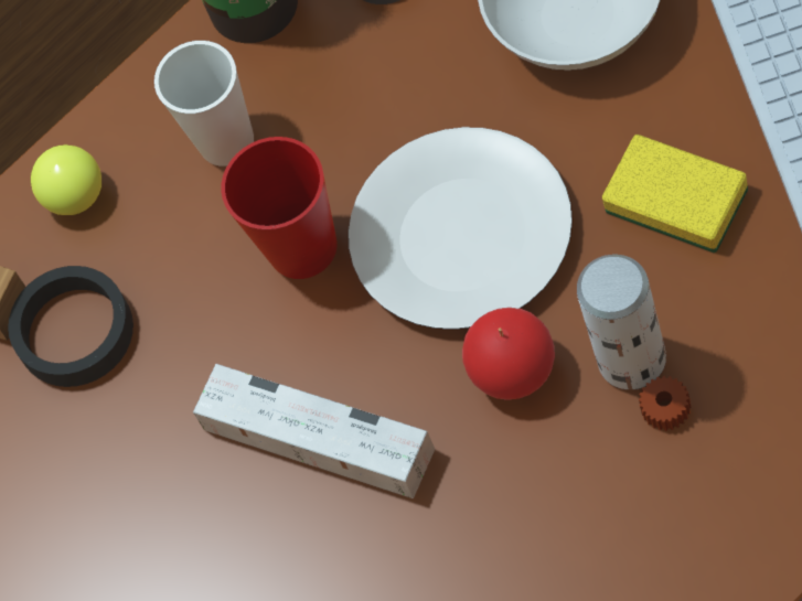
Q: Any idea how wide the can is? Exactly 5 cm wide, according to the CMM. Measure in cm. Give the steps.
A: True size ≈ 5.0 cm, as given
There's nothing to calculate: the width is 5.0 cm.
